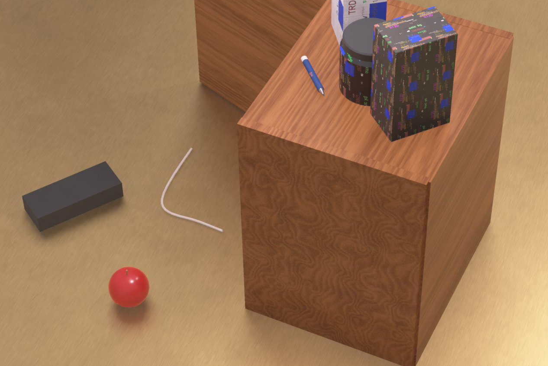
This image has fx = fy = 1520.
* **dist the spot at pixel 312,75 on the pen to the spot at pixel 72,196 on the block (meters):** 0.57
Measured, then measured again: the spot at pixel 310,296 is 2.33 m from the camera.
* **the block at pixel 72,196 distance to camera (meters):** 2.56
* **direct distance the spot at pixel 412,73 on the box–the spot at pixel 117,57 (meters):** 0.96
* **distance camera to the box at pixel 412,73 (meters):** 2.03
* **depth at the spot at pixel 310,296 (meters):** 2.33
